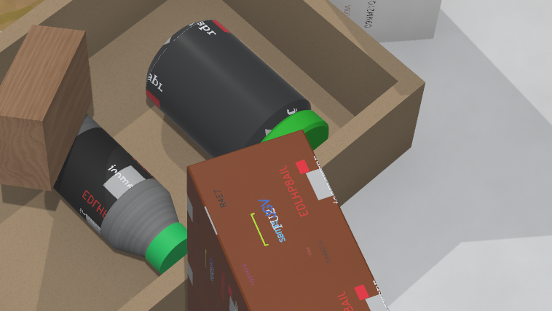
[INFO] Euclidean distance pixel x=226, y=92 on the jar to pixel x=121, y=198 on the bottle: 9 centimetres.
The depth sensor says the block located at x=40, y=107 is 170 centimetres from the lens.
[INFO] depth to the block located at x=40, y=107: 170 centimetres.
